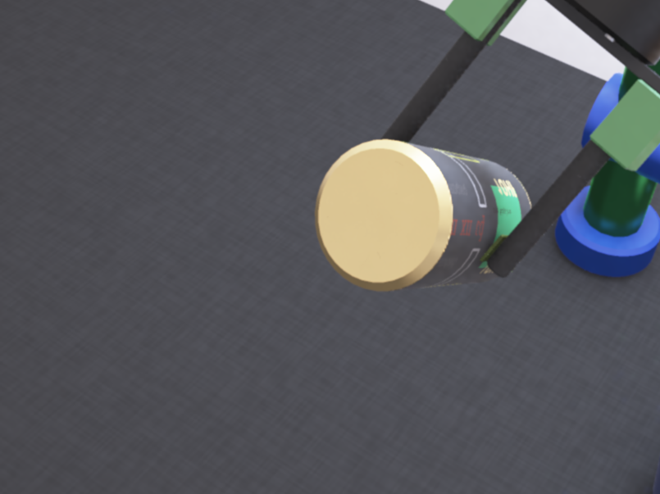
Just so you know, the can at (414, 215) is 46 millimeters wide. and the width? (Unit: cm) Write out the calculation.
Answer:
Physical size ≈ 4.6 cm (as stated)
Answer: 4.6 cm
